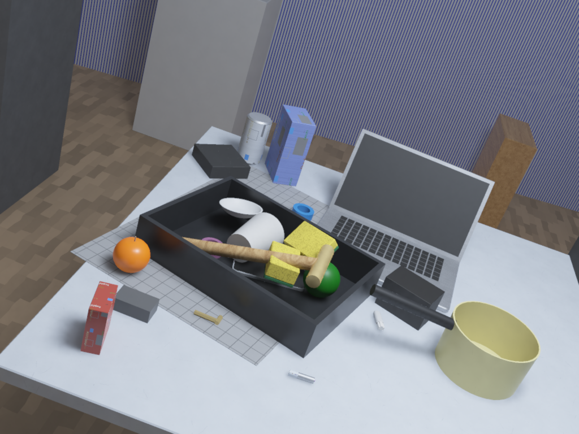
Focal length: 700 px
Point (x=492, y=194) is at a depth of 3.8m.
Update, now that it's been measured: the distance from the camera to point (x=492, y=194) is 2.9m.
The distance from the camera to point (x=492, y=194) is 2.9m.
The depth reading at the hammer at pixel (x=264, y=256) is 1m.
